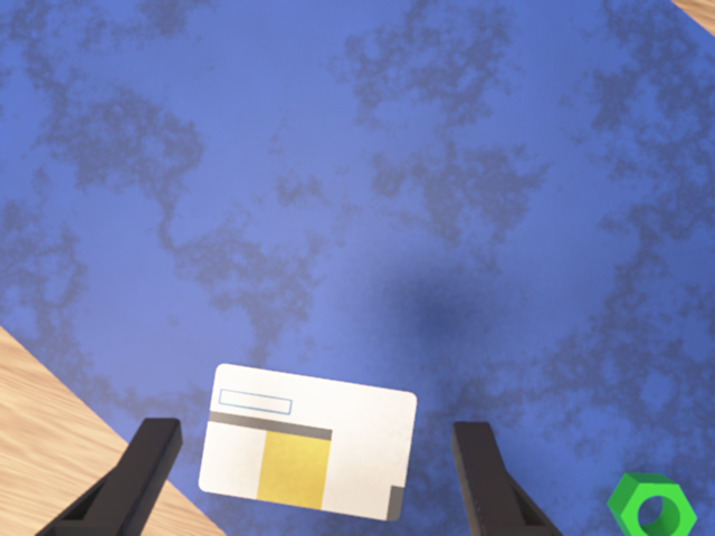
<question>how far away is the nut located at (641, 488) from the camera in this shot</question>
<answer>22.7cm</answer>
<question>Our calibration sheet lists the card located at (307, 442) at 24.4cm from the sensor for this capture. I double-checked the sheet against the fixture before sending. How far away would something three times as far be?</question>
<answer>73.2cm</answer>
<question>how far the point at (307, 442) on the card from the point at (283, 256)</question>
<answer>8cm</answer>
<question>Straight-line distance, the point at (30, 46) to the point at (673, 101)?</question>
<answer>28.1cm</answer>
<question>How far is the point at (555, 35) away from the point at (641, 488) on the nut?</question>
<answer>19.1cm</answer>
